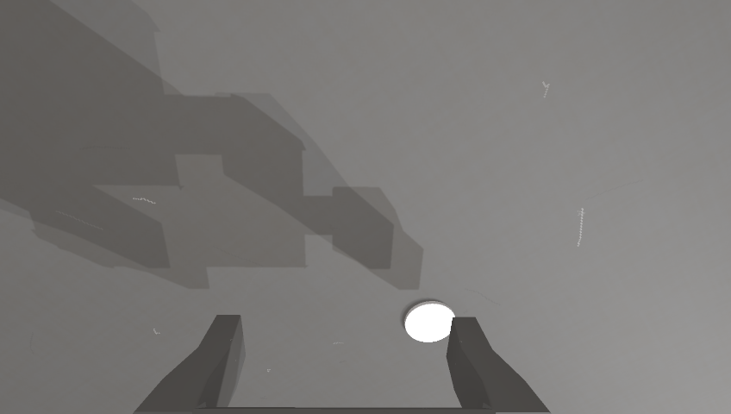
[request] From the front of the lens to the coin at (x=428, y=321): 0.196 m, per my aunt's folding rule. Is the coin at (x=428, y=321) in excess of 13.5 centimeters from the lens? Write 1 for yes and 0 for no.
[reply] 1
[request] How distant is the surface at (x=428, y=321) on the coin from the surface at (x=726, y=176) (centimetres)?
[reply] 12.7
